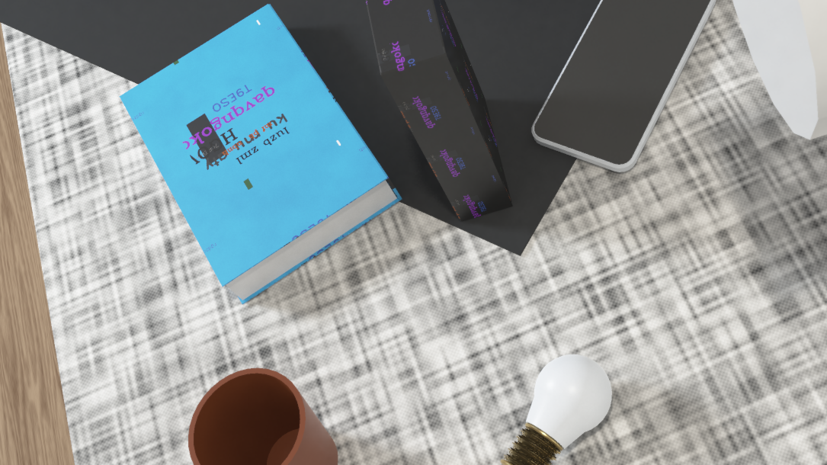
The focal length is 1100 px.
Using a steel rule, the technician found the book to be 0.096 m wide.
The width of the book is 0.096 m.
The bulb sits 0.473 m from the camera.
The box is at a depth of 0.446 m.
